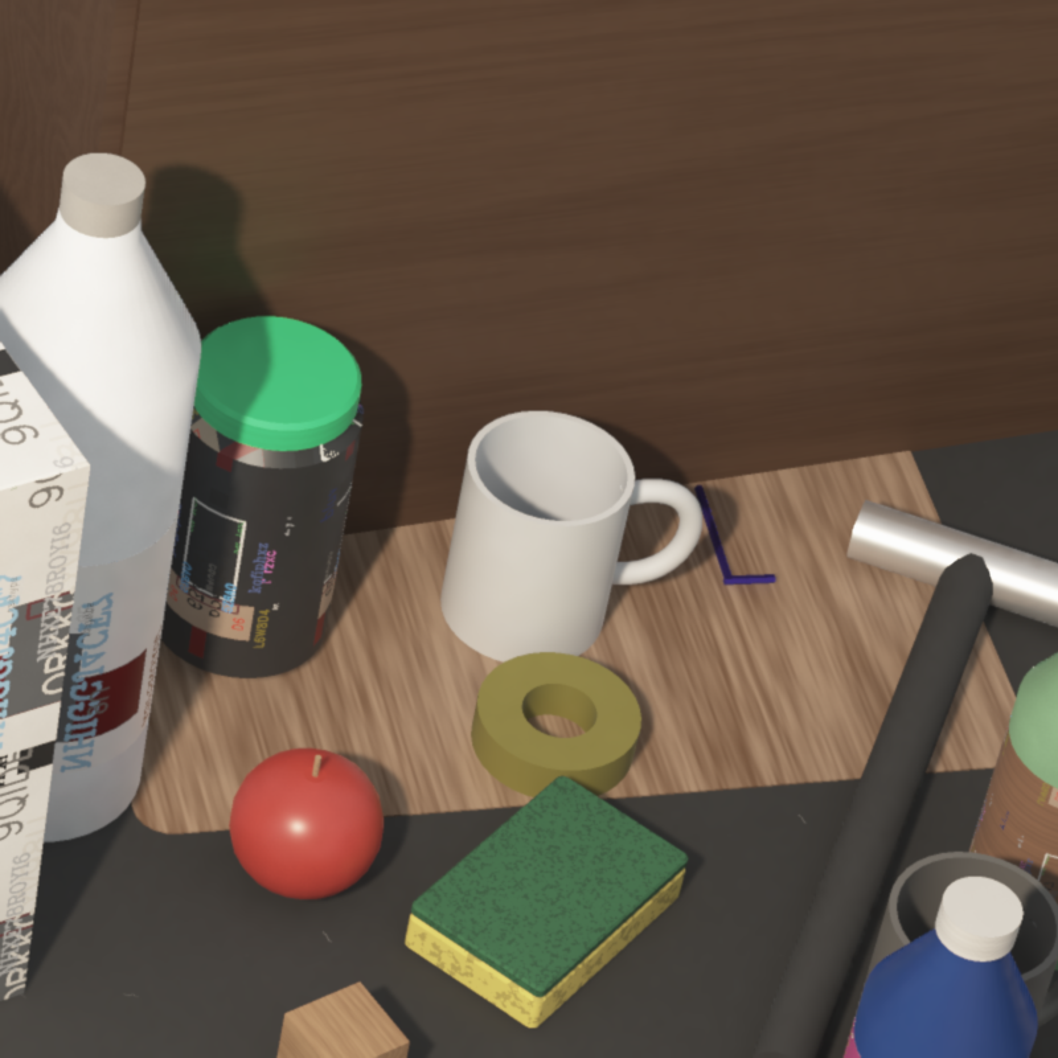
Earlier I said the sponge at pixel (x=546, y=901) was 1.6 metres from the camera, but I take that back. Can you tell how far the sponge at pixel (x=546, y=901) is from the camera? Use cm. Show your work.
Physical span ≈ 7.1 cm
Edge pixels: (489, 837), (604, 963)
Span in the image = sqrt((604 - 489)^2 + (963 - 837)^2) = 171 px
Focal length ≈ 5030 px
Distance = focal length * physical span / span in the image = 5030 * 7.1 / 171 = 208.8 cm
